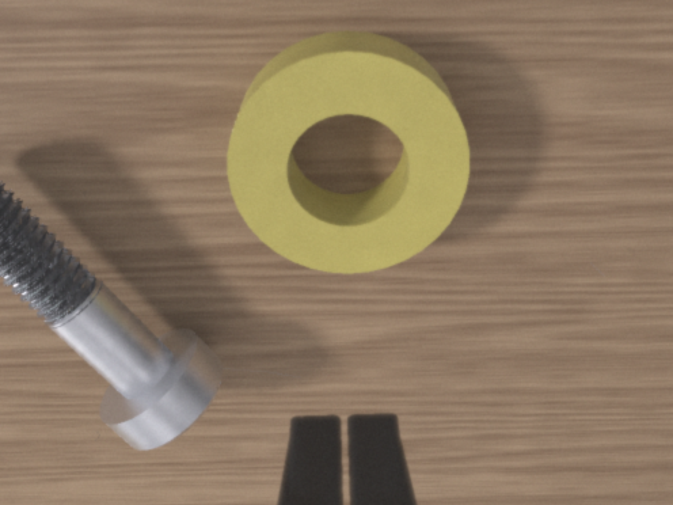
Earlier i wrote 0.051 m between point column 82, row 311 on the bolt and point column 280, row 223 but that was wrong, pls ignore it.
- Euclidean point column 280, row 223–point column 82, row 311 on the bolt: 0.061 m.
